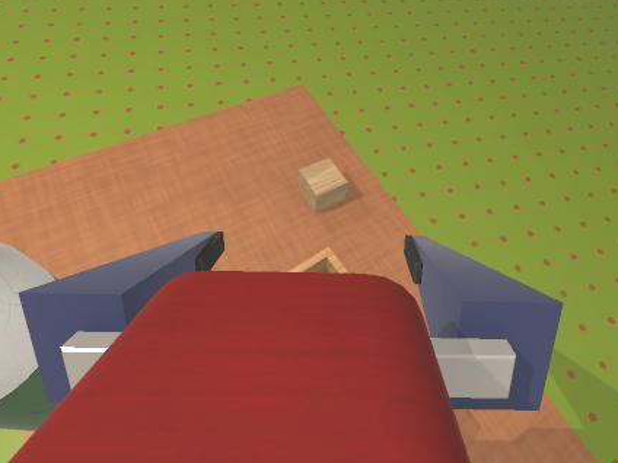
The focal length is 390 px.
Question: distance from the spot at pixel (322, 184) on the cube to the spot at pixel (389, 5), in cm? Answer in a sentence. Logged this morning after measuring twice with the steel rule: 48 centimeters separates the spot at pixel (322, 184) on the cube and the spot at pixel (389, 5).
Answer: It's 48 centimeters.

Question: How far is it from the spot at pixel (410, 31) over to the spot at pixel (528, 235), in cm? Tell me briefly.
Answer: Straight line: 42.8 centimeters.

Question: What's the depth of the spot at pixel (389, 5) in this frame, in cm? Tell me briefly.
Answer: 70 centimeters.

